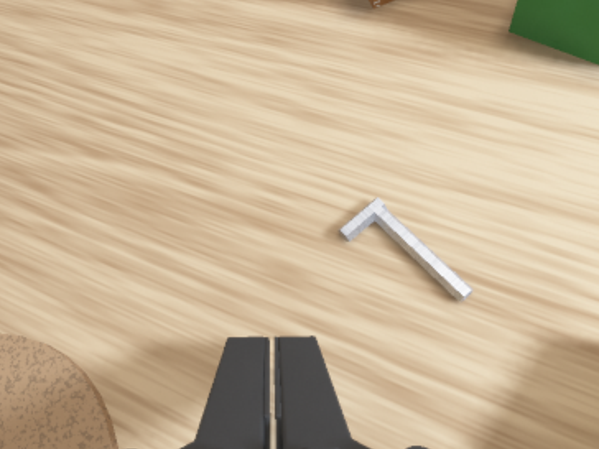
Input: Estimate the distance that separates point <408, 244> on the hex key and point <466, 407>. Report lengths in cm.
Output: It's about 4.5 centimetres.
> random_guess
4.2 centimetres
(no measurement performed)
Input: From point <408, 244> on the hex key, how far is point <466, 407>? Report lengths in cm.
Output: 4.5 centimetres or so.
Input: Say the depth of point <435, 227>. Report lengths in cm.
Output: Roughly 16.7 centimetres from the viewpoint.
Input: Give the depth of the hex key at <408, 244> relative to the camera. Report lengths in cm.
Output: I'd estimate 16.1 centimetres.
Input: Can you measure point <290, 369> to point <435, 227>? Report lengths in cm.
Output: approx 6.9 centimetres
